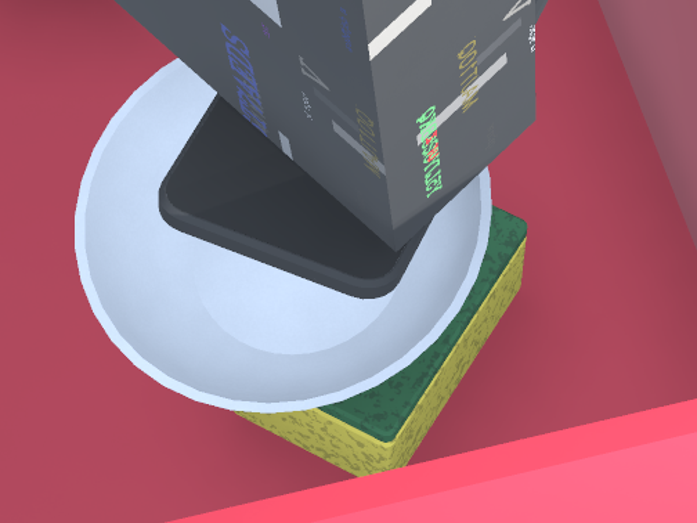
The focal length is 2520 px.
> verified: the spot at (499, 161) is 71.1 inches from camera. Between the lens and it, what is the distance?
71.1 inches
